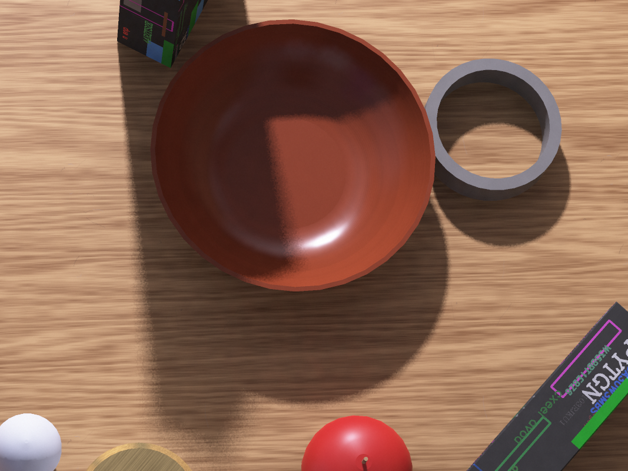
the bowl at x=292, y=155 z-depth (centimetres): 145
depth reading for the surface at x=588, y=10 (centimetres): 151
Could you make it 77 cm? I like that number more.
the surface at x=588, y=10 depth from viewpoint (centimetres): 151
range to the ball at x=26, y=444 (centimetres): 133
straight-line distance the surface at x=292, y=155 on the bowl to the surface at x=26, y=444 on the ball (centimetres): 27
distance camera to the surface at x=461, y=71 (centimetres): 146
